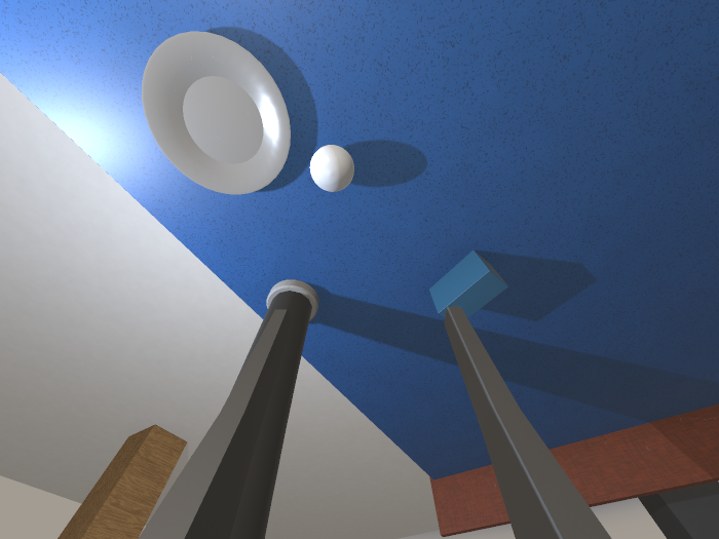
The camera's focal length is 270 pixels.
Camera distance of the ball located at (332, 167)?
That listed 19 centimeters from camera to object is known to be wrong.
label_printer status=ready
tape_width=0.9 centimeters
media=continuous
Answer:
32.3 centimeters
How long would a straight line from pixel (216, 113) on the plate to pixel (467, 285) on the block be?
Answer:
41.1 centimeters
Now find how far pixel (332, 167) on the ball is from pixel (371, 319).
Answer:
29.9 centimeters
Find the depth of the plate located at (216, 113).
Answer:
34 centimeters
